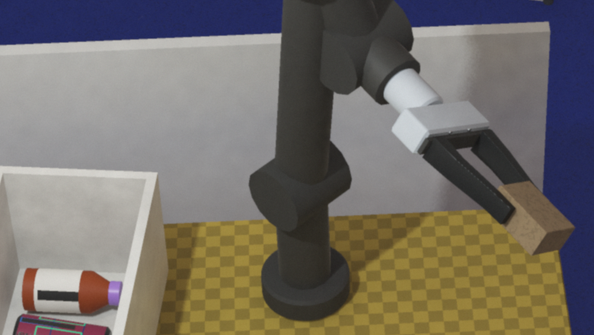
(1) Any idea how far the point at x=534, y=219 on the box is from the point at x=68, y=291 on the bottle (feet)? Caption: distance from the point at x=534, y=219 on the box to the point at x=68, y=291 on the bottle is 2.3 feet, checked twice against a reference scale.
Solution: The stated value is 2.3 feet.
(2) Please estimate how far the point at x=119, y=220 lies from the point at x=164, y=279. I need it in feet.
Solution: Straight line: 0.3 feet.
